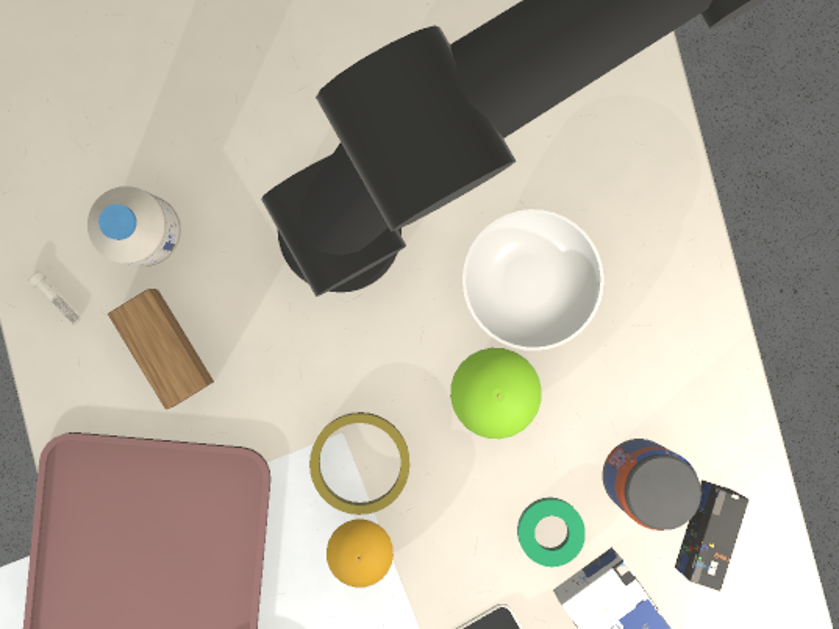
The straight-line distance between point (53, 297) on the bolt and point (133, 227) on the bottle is 0.17 meters.
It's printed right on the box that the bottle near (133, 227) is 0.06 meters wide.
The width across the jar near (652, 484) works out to 0.06 meters.
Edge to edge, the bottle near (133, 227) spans 0.06 meters.
